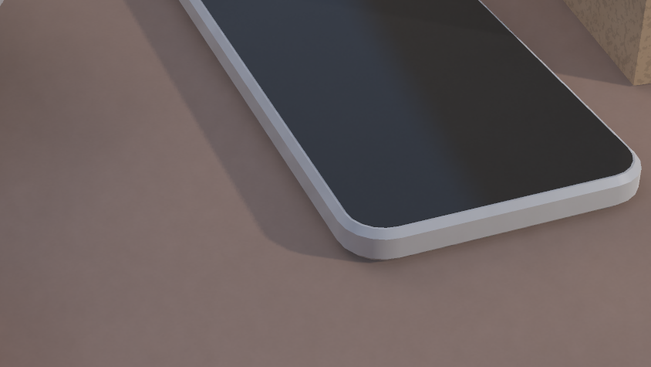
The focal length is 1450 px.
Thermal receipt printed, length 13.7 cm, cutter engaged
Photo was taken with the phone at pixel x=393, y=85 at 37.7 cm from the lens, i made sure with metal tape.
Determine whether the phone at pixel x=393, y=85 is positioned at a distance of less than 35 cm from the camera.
No
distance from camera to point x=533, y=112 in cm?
36.7
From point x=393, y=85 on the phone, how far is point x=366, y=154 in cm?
3.3
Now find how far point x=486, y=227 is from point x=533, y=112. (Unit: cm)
4.5
